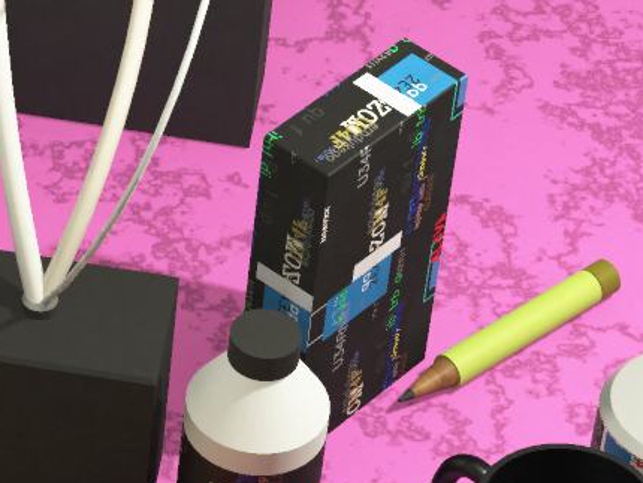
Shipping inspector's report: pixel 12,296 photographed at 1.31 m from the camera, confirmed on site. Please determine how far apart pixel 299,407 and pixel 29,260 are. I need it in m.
0.09 m

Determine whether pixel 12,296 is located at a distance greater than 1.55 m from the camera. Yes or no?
No

